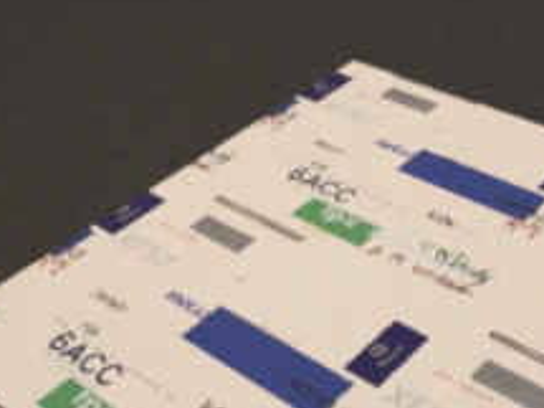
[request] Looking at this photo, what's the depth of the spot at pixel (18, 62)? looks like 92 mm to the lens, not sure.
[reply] Estimated at 243 mm.
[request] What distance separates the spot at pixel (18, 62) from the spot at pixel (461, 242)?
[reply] Around 132 mm, point to point.
